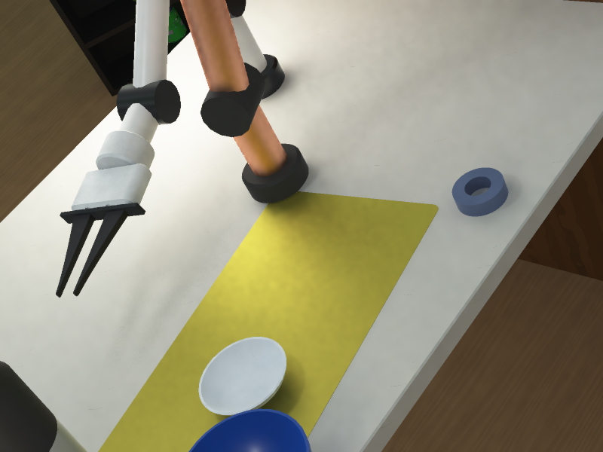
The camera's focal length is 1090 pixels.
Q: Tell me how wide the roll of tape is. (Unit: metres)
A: 0.06
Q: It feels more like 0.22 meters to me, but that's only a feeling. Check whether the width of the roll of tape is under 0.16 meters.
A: yes
